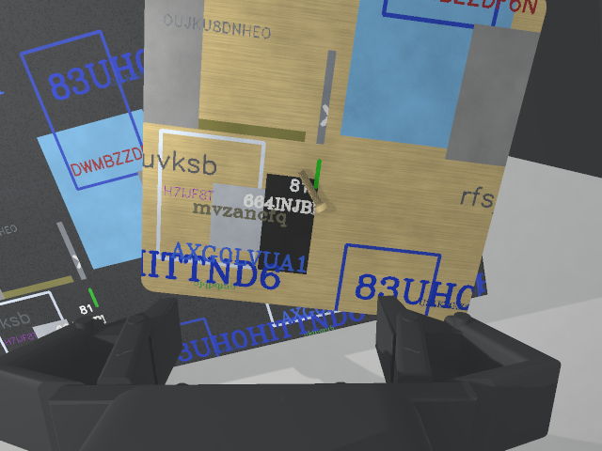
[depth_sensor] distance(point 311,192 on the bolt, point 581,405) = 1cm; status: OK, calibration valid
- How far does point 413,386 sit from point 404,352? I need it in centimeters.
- About 1.1cm.
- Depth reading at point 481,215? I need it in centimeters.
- About 42.5cm.
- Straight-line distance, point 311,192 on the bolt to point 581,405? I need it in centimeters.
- I think there's been a mix-up: it looks like 153.7cm, not 1cm.
